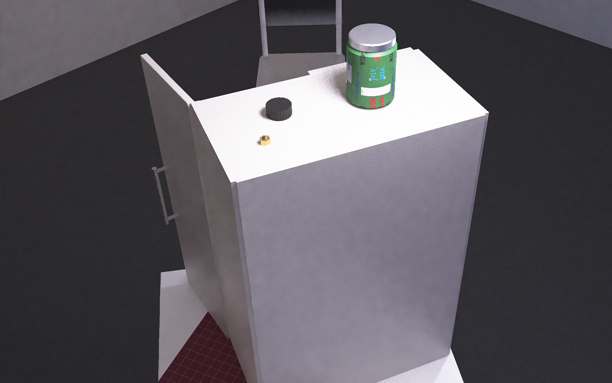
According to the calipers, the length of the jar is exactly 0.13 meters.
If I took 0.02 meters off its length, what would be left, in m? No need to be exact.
0.11
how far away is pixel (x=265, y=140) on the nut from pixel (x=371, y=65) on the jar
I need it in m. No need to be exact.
0.2
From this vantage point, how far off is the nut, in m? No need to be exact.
1.02
